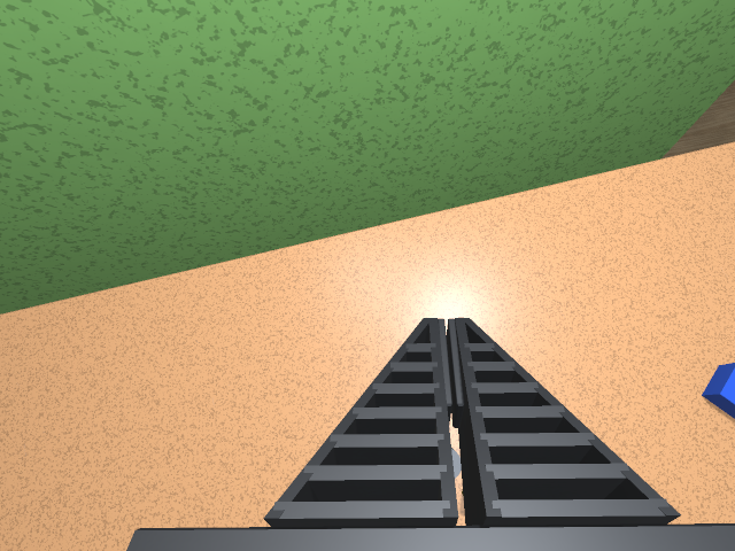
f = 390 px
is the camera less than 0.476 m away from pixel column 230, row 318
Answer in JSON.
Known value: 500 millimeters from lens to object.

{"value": false}

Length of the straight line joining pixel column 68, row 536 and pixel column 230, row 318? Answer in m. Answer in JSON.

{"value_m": 0.266}

